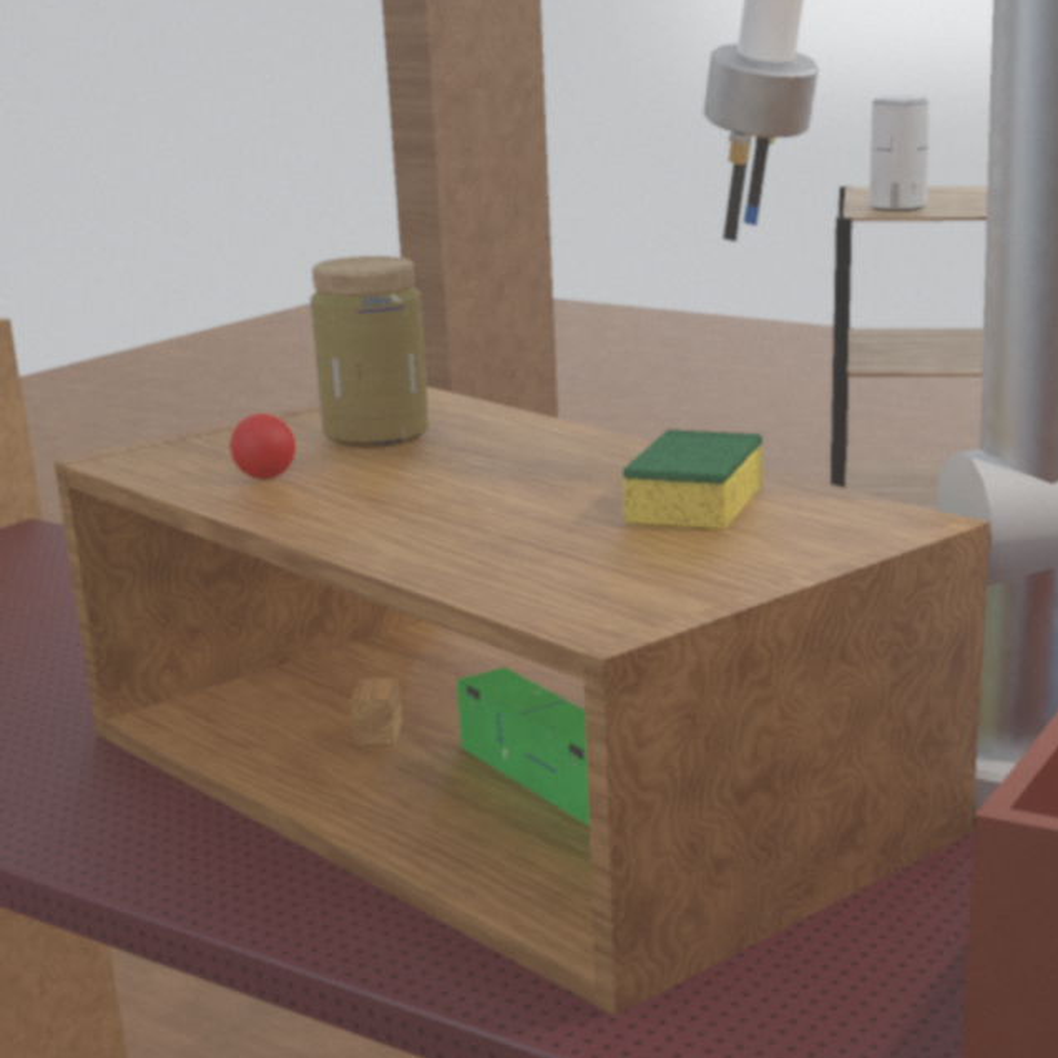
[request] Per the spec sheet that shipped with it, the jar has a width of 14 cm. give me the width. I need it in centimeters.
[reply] 14 cm
